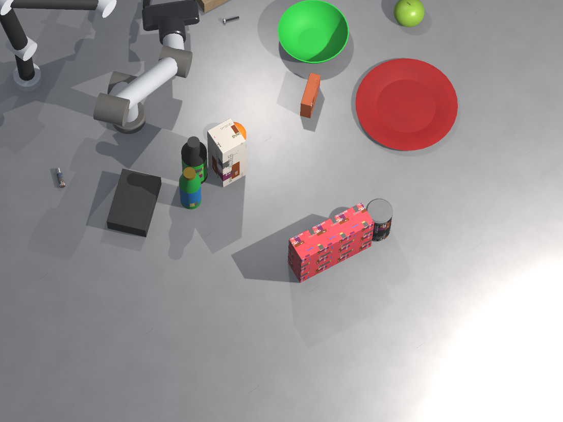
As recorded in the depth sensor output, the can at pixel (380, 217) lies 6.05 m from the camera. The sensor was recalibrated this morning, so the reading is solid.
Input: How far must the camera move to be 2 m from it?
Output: That would be 4.05 m.
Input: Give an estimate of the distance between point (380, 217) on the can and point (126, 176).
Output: I get 0.71 m.
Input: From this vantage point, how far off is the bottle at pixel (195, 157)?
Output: Depth: 6.08 m.
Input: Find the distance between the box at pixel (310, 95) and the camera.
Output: It's 6.25 m away.
